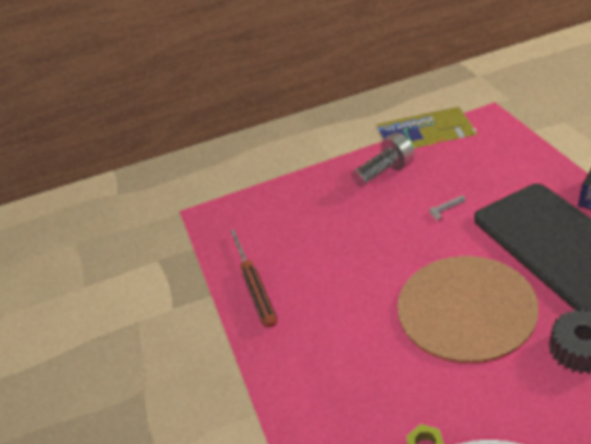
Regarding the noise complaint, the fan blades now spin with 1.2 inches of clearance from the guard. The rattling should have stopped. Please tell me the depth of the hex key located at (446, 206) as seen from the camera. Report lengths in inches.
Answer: 18.3
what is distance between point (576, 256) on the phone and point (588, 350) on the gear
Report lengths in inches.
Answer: 3.6
